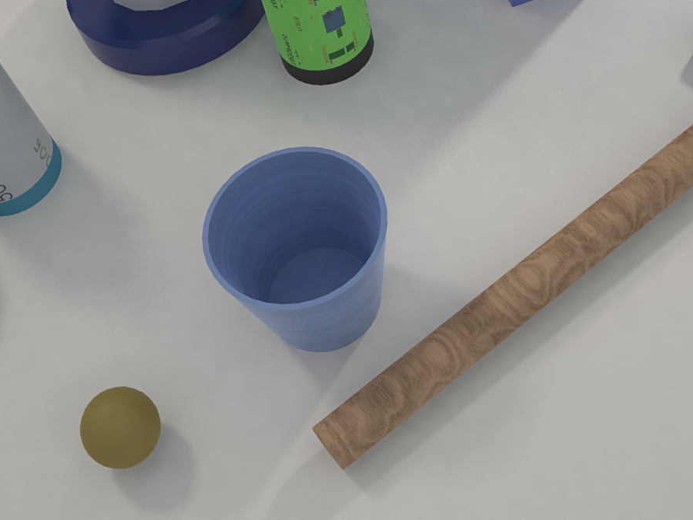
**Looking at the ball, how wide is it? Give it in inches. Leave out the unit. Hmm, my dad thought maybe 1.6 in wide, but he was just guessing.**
1.5

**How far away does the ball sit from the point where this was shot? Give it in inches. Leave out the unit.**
18.7

